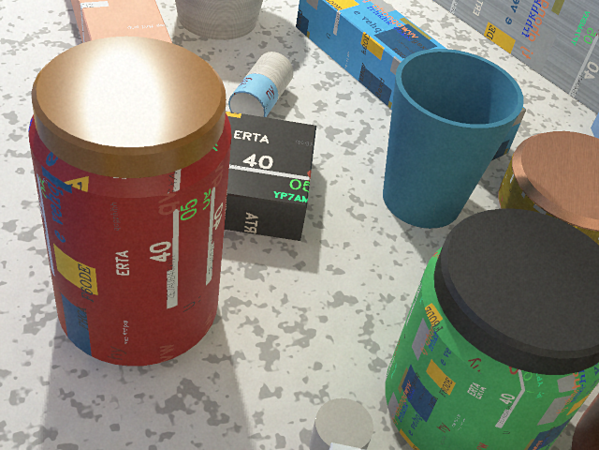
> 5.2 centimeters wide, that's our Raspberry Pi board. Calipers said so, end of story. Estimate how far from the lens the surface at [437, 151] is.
40.7 centimeters.
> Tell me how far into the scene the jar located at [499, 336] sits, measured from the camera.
28.3 centimeters.
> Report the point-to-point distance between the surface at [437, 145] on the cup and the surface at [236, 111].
15 centimeters.
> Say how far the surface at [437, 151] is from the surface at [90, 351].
20.1 centimeters.
